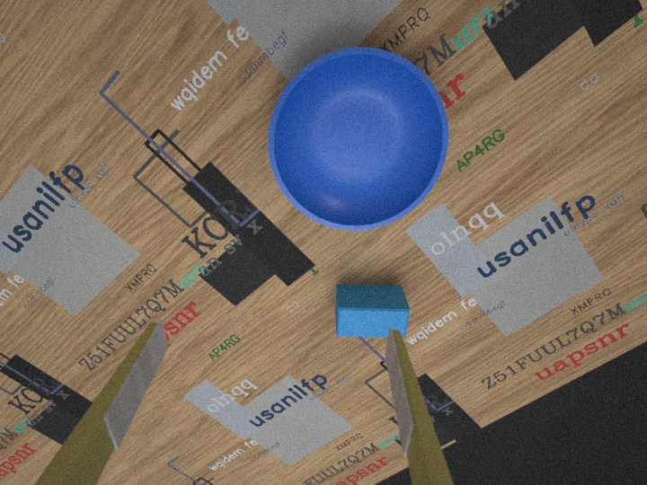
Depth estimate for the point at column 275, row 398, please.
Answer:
Around 30.2 cm.
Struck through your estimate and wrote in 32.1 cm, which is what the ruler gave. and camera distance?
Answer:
32.1 cm.
